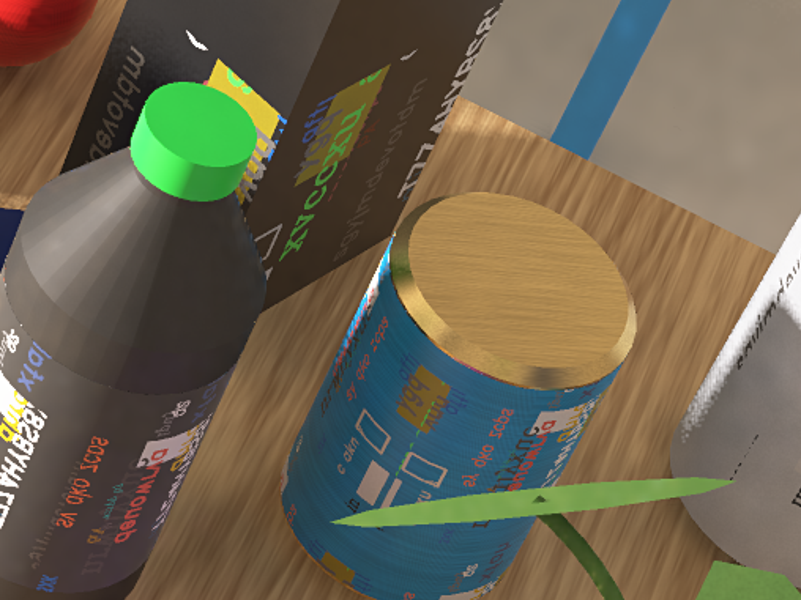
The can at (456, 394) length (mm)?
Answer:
126
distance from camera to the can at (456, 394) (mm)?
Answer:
1114
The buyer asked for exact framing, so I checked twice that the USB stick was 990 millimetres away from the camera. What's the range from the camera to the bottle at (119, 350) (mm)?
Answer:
1046
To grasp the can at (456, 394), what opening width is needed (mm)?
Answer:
73
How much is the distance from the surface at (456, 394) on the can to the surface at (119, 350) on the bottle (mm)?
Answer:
108
